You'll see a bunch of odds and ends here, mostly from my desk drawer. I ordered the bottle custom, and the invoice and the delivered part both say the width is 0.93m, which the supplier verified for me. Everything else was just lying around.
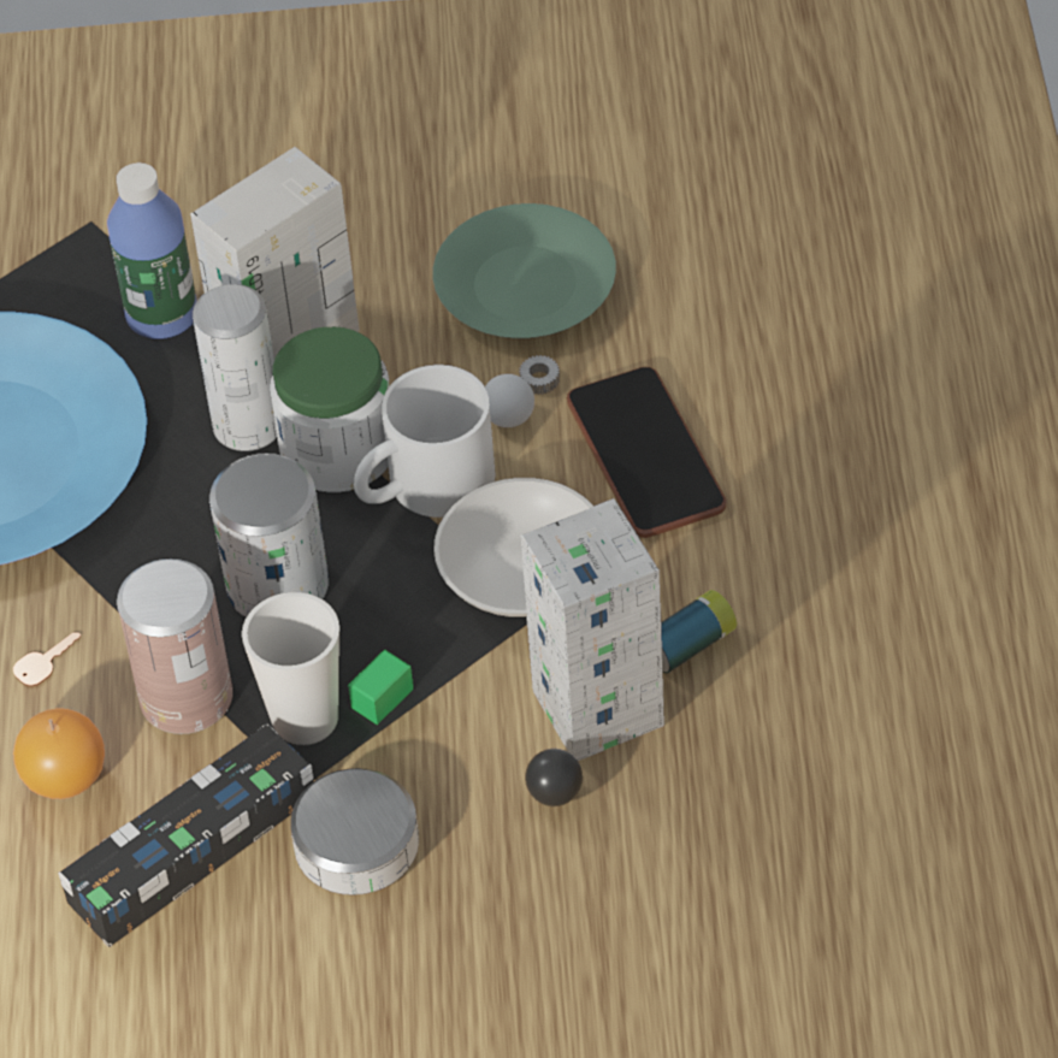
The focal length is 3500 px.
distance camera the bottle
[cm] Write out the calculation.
0.93m can't be right, so I'll go by the picture.
Real size ~ 5.4 cm
Opposite edges: (115, 257), (185, 243)
Size in pixels = sqrt((185 - 115)**2 + (257 - 243)**2) = 71 px
Depth = focal length * real size / size in pixels = 3500 * 5.4 / 71 = 266.2 cm
